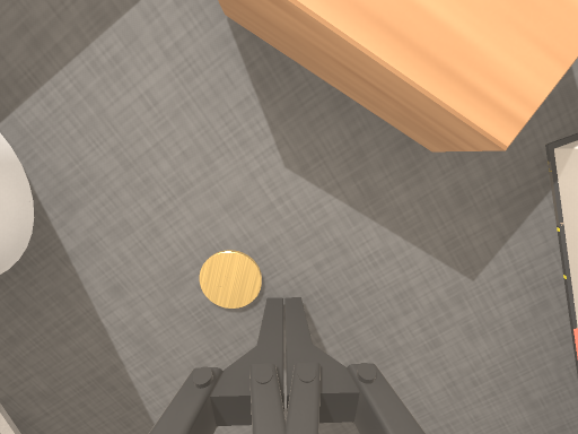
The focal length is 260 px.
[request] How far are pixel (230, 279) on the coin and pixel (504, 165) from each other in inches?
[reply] About 3.9 inches, straight-line.
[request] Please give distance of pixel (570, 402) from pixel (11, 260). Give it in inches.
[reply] Approximately 8.8 inches.
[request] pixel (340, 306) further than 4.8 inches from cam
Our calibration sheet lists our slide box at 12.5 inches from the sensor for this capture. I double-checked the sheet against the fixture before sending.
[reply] No.
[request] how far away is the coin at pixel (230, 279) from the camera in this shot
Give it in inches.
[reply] That's 3.6 inches.
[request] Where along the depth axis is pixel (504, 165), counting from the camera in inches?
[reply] Around 3.3 inches.
